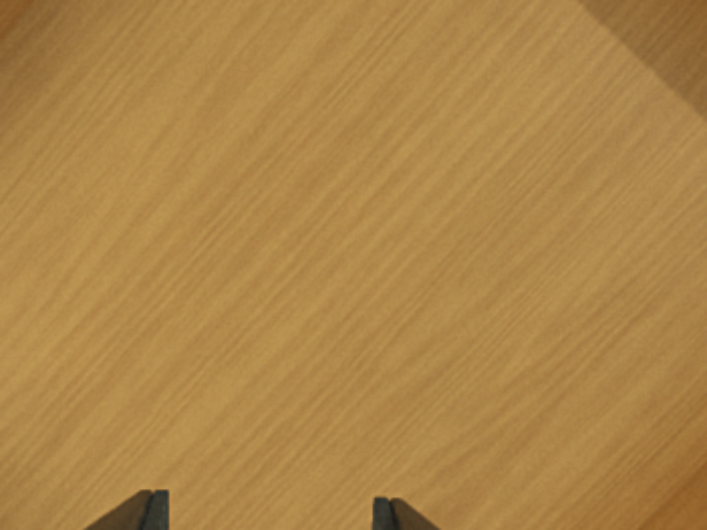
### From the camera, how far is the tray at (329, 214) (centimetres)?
30

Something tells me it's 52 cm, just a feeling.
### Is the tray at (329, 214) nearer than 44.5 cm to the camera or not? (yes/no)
yes

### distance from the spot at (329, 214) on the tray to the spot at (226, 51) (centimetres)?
6

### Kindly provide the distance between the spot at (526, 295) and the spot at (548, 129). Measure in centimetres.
5.3

